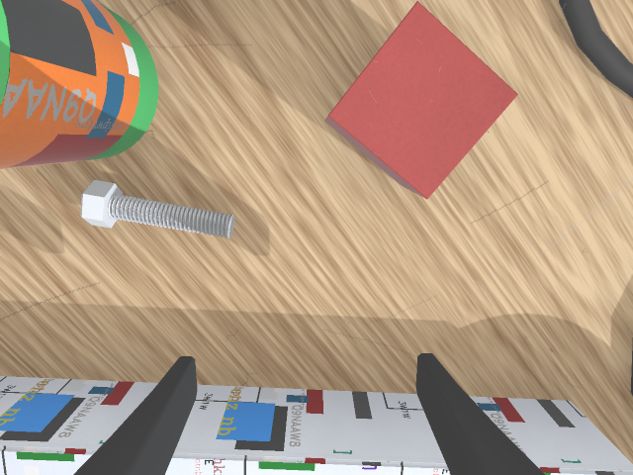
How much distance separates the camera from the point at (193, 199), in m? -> Measured from the camera, the point at (193, 199) is 0.139 meters away.
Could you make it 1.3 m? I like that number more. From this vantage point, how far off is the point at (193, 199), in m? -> In camera coordinates, the point at (193, 199) has a depth of 0.139 meters.
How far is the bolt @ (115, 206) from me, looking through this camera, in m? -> The distance between the lens and the bolt @ (115, 206) is 0.13 meters.
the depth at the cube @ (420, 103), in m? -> Seen from the camera, the cube @ (420, 103) lies at a depth of 0.102 meters.
